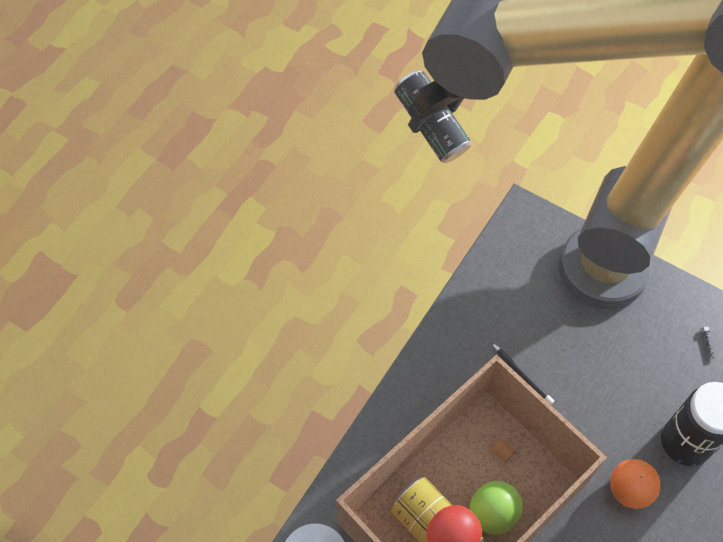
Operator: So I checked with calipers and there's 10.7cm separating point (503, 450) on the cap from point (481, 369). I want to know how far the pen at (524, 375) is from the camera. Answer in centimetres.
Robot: 116.7
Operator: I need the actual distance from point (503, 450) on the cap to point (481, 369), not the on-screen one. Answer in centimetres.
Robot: 10.7
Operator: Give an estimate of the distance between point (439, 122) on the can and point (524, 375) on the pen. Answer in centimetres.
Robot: 32
